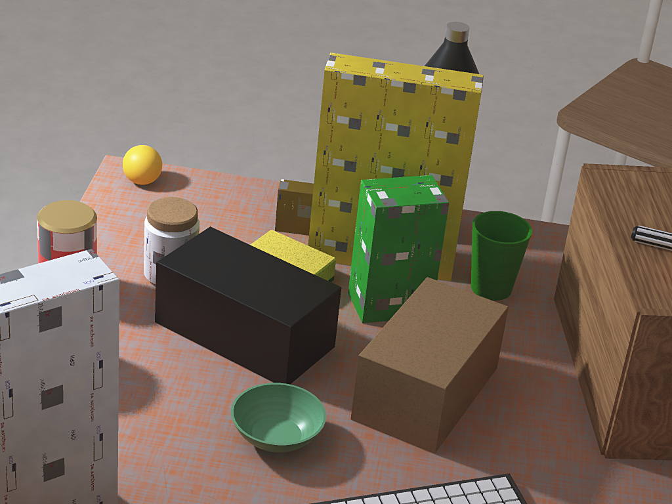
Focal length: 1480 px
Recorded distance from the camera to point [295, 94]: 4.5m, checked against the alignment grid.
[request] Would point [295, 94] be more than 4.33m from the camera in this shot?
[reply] Yes
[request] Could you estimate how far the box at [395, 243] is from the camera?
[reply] 1.98m
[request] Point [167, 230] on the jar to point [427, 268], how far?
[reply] 0.36m
